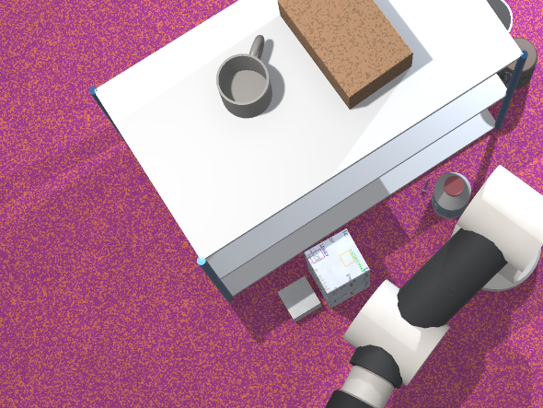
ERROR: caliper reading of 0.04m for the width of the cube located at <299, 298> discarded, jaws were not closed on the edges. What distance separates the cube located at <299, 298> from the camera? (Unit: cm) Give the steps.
Physical span ≈ 4.6 cm
Edges: (286, 306), (312, 291)
Apparent span = √((312 - 286)² + (306 - 291)²) = 30 px
Focal length ≈ 1600 px
Depth = focal length · physical span / apparent span = 1600 · 4.6 / 30 = 245.3 cm
